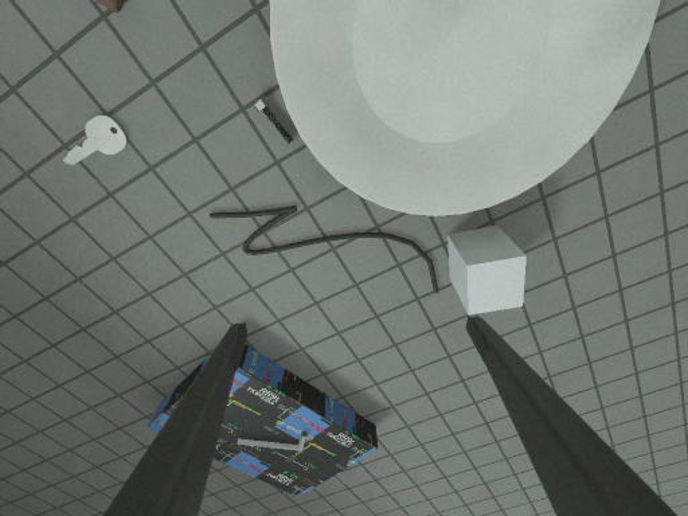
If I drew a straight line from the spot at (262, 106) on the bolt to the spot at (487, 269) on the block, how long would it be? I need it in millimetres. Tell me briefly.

164 mm or so.

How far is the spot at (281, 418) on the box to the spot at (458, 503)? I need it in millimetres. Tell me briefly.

They're about 286 mm apart.

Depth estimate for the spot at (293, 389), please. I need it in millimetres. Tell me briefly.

305 mm.

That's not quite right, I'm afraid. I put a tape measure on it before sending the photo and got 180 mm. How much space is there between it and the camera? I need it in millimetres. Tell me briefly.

180 mm.

